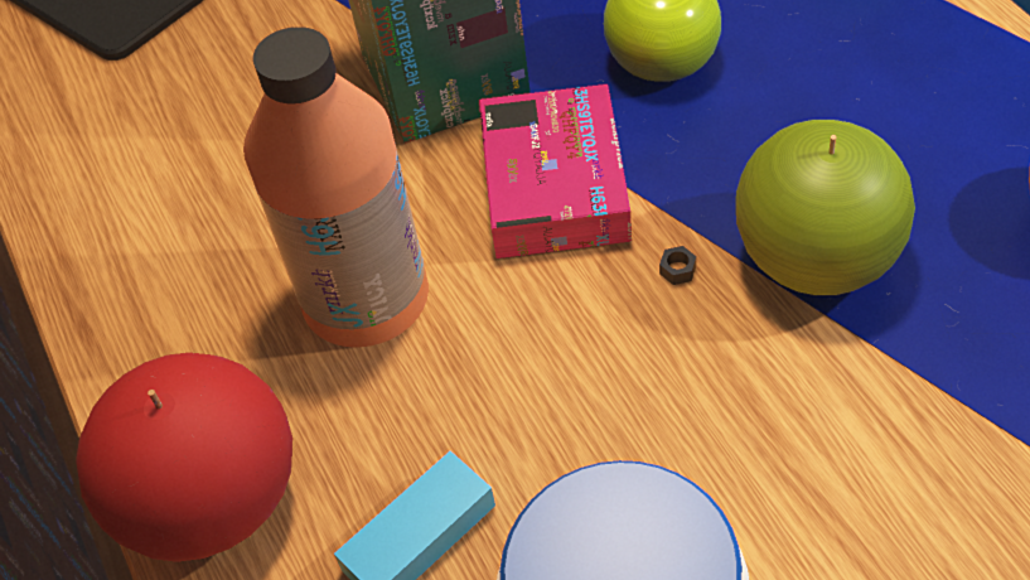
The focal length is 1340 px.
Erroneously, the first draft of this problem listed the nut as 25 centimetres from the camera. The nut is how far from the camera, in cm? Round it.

65 centimetres

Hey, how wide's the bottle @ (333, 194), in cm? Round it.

6 centimetres

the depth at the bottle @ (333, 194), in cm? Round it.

55 centimetres

